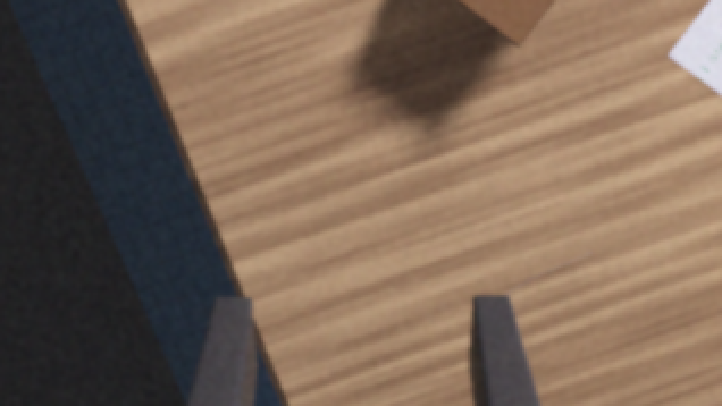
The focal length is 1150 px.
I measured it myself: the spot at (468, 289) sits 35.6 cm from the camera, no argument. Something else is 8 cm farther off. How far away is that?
That comes to 43.6 cm.

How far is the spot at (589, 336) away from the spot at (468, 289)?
It comes to 4.4 cm.

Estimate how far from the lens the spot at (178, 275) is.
158.9 cm.

